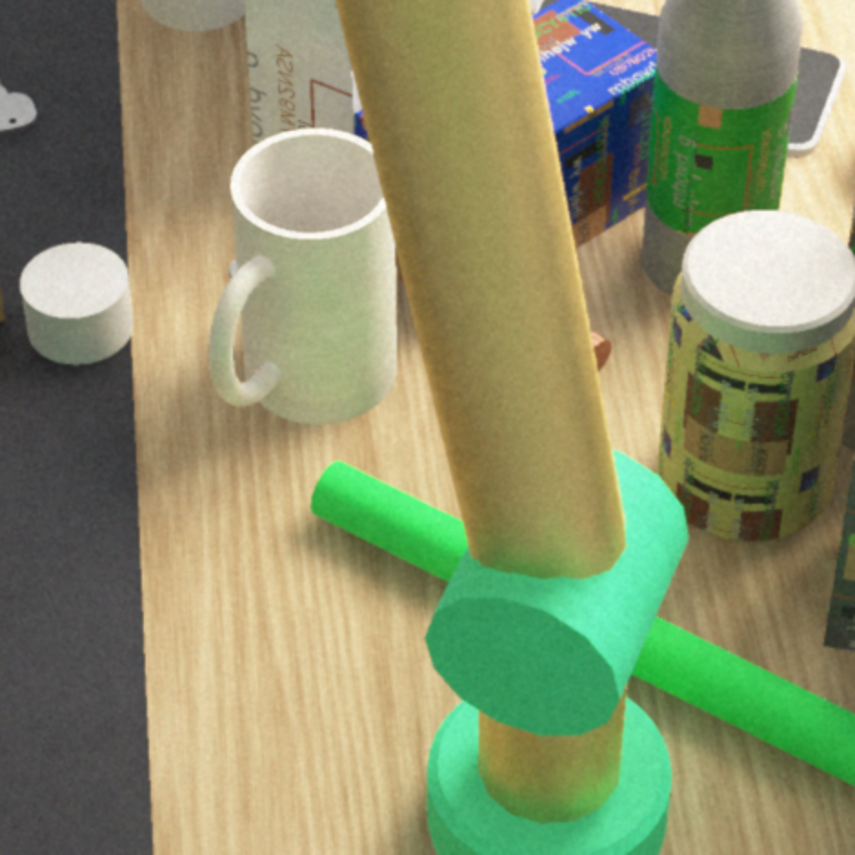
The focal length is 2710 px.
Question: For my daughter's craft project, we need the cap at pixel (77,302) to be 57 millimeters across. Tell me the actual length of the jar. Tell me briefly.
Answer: Looks like 137 millimeters.

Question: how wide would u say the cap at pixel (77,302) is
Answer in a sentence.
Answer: I'd say 46 millimeters.

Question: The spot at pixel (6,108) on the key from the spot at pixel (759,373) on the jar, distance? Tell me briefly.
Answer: Roughly 442 millimeters in a straight line.

